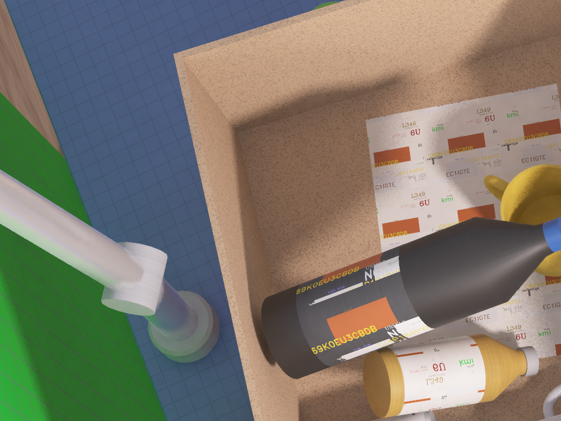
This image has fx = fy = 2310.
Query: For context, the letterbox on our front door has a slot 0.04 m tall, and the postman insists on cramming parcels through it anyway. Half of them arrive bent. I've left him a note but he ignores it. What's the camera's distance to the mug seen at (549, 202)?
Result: 2.43 m
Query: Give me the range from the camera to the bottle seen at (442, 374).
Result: 2.29 m
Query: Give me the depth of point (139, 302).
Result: 2.28 m
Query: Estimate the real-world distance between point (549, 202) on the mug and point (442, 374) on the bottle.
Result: 0.25 m
